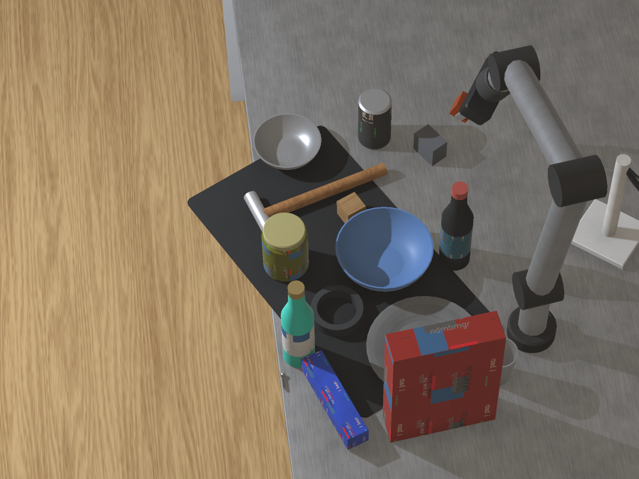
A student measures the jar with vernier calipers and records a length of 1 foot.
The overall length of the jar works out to 1 foot.
